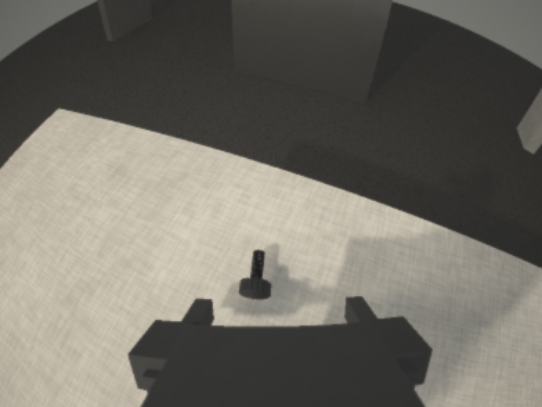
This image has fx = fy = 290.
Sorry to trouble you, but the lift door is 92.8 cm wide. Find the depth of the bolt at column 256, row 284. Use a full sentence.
Seen from the camera, the bolt at column 256, row 284 lies at a depth of 15.9 cm.

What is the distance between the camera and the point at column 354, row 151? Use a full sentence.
The range from the camera to the point at column 354, row 151 is 114.5 cm.

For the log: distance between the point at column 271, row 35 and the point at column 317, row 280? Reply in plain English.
Straight-line distance, the point at column 271, row 35 to the point at column 317, row 280: 137.9 cm.

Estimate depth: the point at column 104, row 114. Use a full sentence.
Seen from the camera, the point at column 104, row 114 lies at a depth of 131.9 cm.

